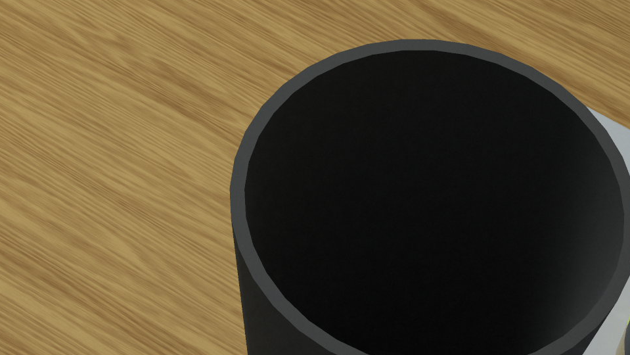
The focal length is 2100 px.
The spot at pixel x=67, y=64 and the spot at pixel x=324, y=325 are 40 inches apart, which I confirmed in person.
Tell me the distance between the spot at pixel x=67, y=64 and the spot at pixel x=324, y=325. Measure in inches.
40 inches, as you mentioned.
